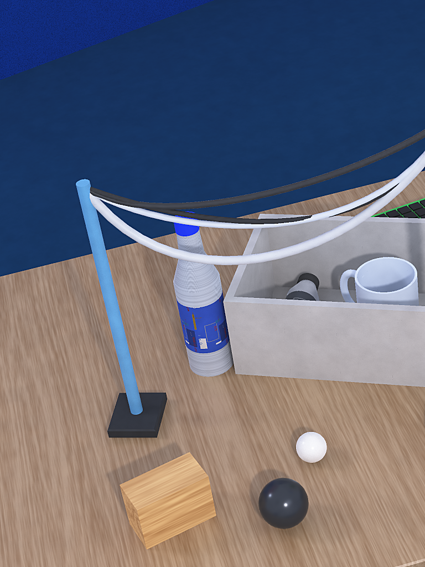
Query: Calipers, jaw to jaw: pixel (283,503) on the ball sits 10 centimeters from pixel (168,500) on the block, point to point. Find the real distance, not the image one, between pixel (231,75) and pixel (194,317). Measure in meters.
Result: 2.04 metres
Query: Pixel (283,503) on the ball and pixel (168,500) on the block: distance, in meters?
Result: 0.1 metres
